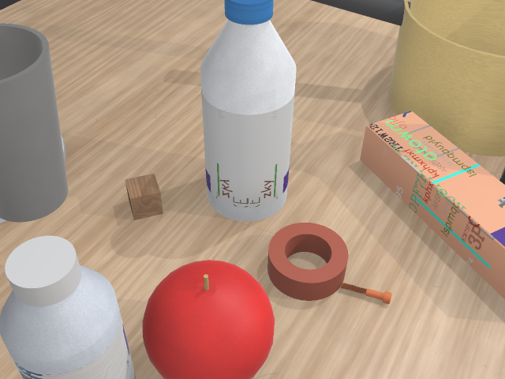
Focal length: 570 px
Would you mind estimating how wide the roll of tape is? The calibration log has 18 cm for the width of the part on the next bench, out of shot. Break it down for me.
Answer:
Distance from the camera ≈ 38.3 cm
Edges: (267, 261), (346, 261)
Size in the image = 346 - 267 = 79 px
Real size = distance from the camera · size in the image / focal length = 38.3 · 79 / 570 = 5.3 cm
